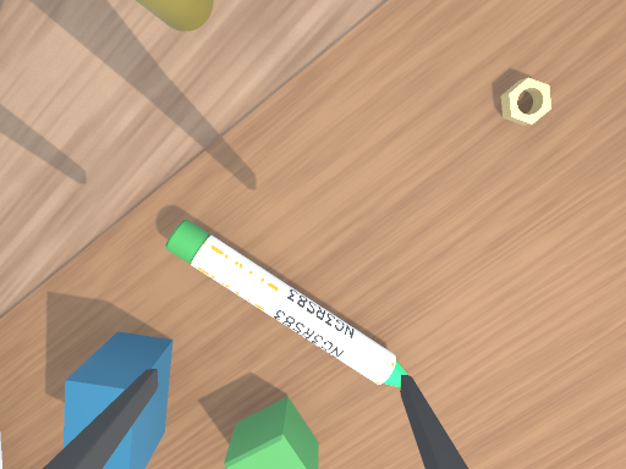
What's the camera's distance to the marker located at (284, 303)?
About 0.184 metres
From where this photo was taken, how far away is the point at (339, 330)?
About 0.188 metres
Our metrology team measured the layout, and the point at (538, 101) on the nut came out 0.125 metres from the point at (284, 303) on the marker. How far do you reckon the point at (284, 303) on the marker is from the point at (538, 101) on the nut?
0.125 metres
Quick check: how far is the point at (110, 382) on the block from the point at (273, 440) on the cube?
About 0.066 metres
